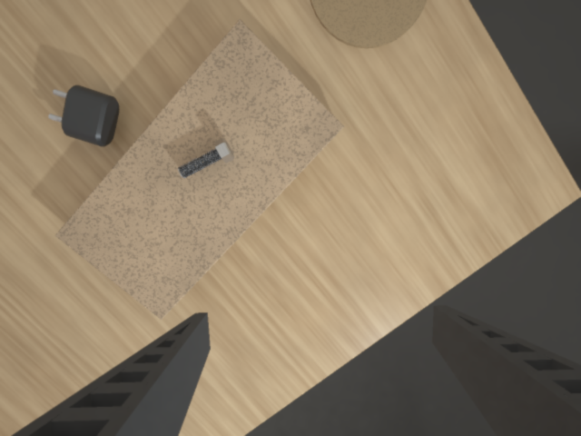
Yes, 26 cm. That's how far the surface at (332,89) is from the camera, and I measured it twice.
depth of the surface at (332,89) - 26 cm
